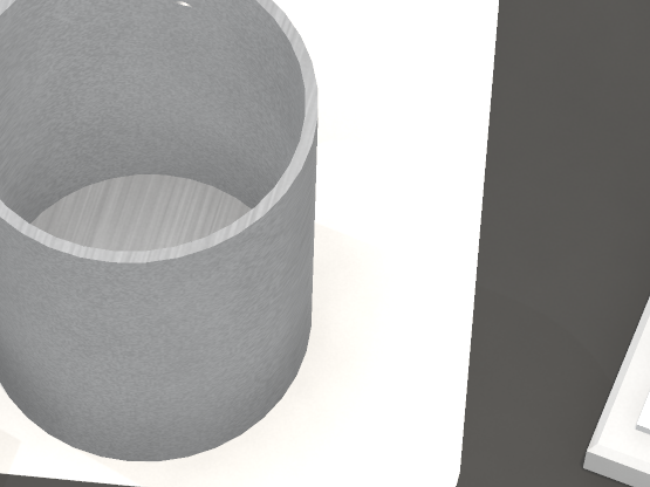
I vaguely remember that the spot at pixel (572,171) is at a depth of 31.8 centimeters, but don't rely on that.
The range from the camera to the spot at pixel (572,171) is 84.3 centimeters.
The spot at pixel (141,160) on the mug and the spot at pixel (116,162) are 0.7 centimeters apart.
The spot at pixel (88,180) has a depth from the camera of 83.1 centimeters.
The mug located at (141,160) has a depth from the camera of 82.9 centimeters.
